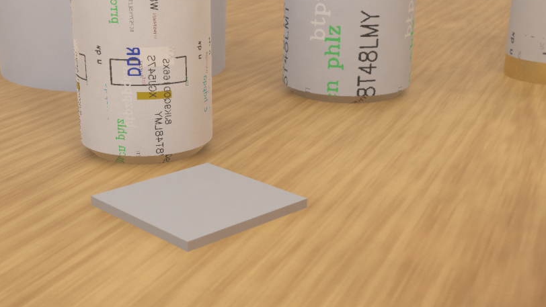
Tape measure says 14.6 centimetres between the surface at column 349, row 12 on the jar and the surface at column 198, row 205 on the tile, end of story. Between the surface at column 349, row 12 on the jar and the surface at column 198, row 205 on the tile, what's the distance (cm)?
14.6
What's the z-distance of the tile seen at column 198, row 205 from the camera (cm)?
23.3
